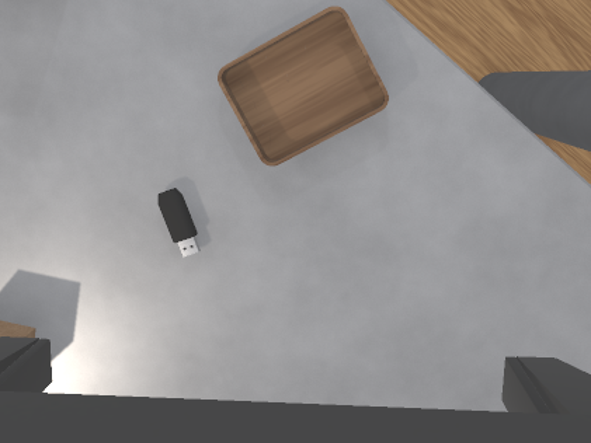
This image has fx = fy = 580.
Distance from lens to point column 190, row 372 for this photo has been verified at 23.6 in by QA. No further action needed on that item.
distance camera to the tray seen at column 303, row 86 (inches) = 20.2
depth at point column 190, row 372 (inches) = 23.6
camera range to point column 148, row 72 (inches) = 20.8
